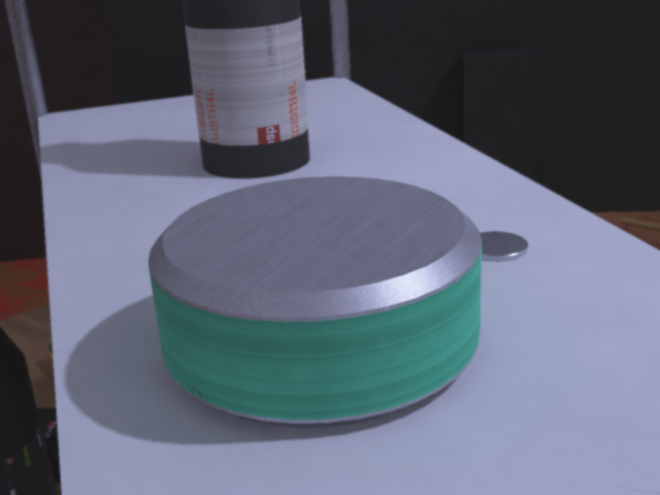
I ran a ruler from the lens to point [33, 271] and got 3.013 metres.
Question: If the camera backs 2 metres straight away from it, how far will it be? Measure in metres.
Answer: 5.013 metres

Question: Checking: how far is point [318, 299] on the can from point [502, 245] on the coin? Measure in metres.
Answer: About 0.116 metres

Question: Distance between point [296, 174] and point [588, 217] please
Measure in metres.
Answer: About 0.126 metres

